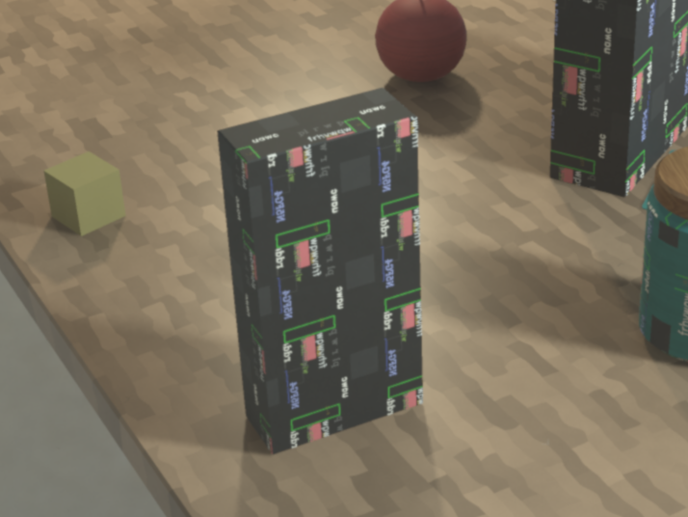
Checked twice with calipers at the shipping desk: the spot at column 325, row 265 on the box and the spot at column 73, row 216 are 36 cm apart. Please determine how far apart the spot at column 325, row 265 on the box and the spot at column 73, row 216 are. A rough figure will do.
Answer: 36 cm
